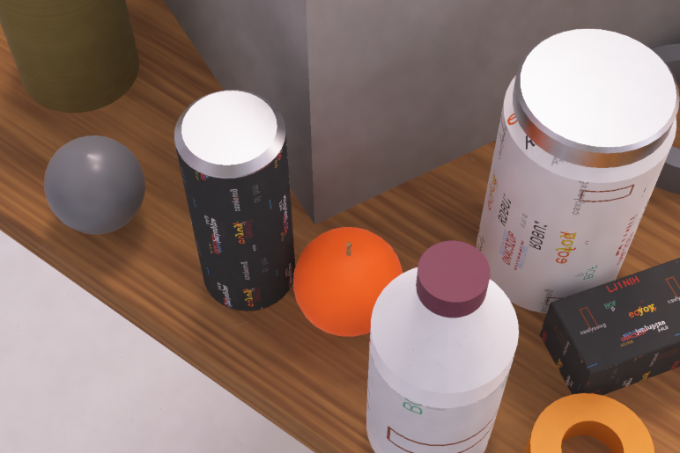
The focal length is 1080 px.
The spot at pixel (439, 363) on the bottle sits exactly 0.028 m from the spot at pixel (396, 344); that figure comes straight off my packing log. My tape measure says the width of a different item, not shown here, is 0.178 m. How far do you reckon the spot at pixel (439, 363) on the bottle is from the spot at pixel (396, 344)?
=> 0.028 m
